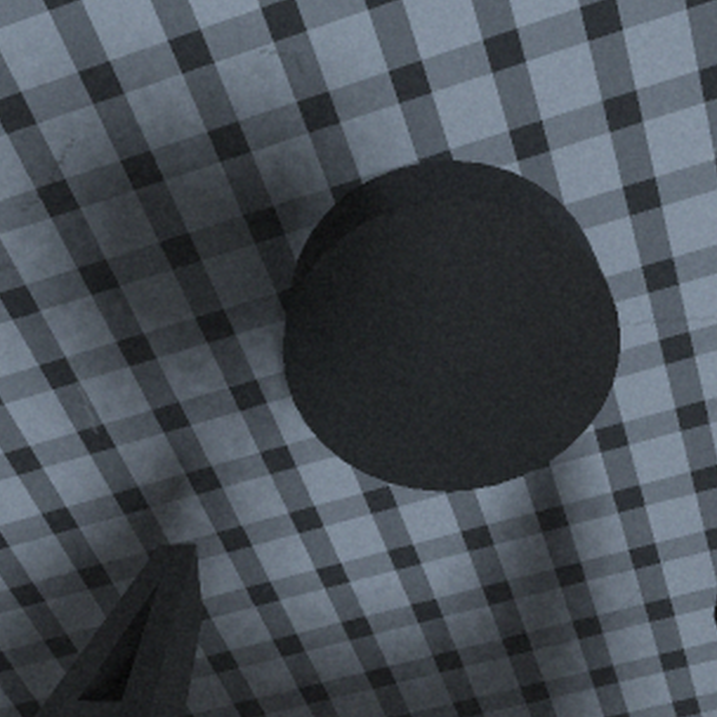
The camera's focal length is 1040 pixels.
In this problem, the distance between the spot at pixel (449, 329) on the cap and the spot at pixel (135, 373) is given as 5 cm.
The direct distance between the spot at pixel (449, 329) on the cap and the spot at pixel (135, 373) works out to 5 cm.
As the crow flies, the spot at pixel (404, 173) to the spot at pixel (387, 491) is 5 cm.
